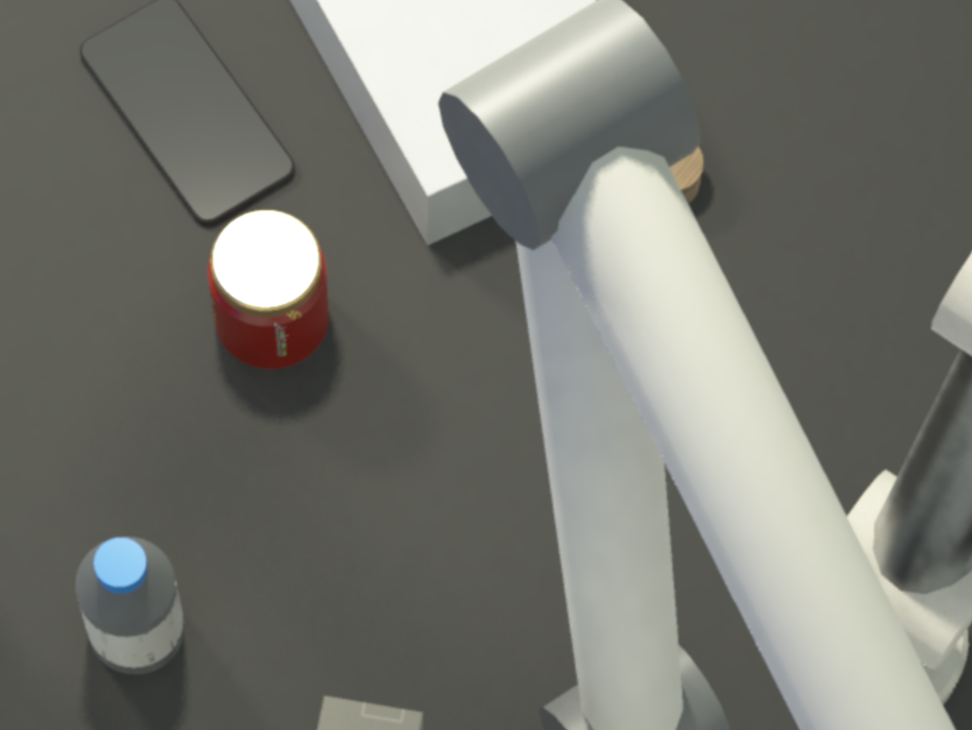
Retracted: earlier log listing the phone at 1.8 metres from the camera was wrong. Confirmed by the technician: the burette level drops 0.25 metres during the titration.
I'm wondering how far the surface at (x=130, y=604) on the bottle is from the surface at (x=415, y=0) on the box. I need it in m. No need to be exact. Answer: 0.4
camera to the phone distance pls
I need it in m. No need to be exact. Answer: 2.3
